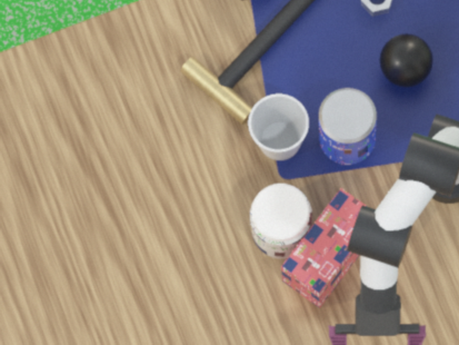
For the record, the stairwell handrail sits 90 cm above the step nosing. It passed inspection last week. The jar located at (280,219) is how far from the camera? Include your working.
Actual span ≈ 8.0 cm
Edges: (253, 200), (303, 238)
Apparent span = √((303 - 253)² + (238 - 200)²) = 63 px
Focal length ≈ 2850 px
Distance = focal length × actual span / apparent span = 2850 × 8.0 / 63 = 361.9 cm
